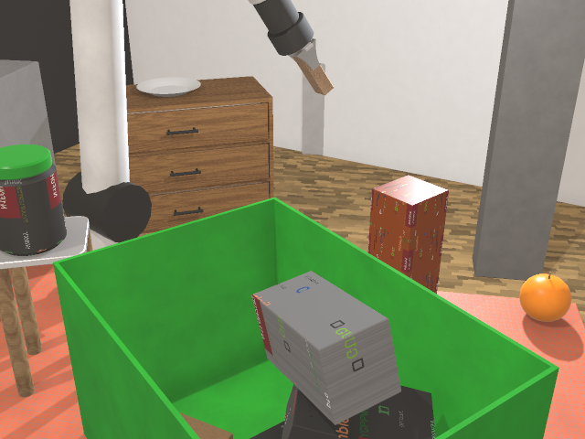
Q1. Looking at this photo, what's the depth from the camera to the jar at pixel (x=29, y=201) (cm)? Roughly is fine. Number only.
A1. 70

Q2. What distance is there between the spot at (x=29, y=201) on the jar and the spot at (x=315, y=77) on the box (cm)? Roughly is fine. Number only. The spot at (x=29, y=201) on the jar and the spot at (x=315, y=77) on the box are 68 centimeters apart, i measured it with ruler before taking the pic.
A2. 68

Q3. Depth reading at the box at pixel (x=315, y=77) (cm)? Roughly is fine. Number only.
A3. 124

